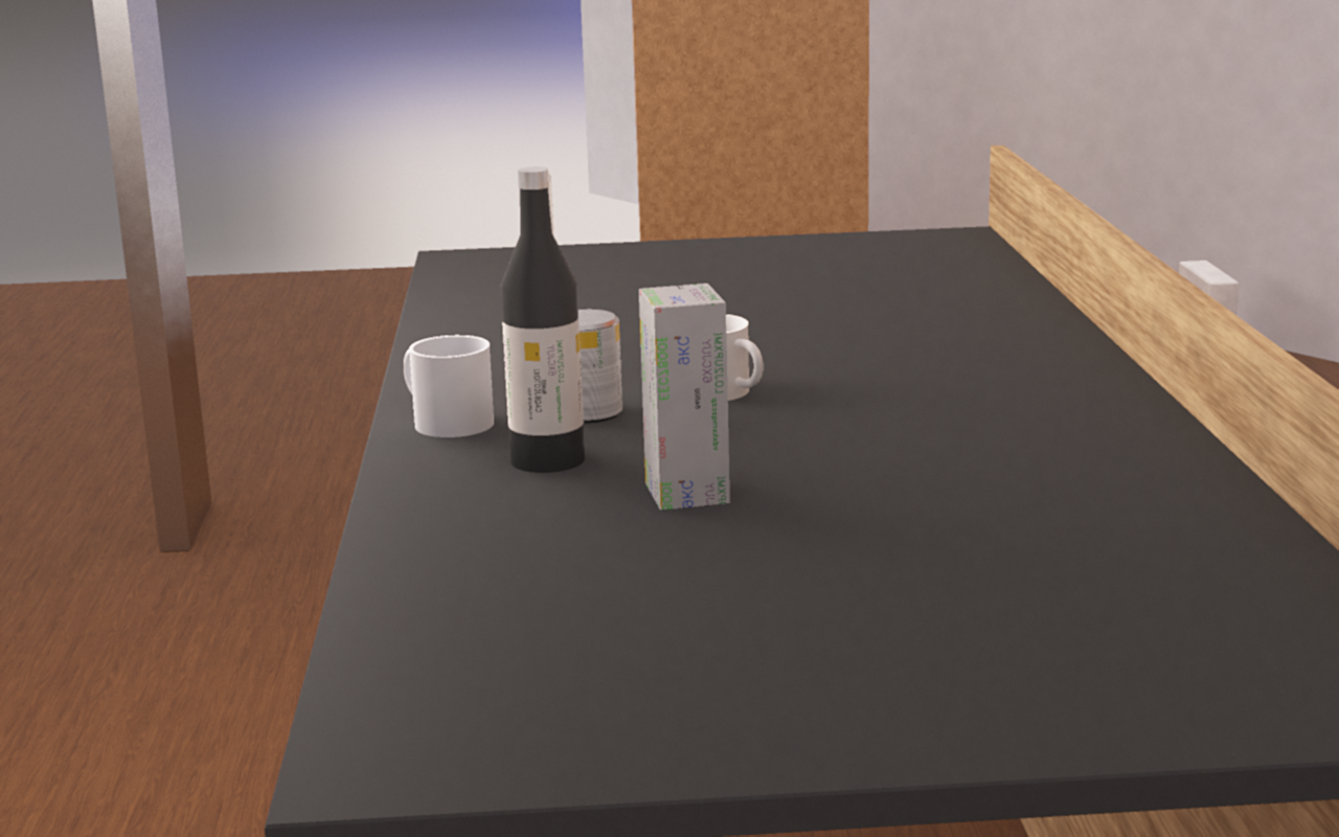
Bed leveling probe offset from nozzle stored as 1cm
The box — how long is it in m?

It's about 0.21 m long.

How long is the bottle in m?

close to 0.31 m

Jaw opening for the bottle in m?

Something like 0.07 m.

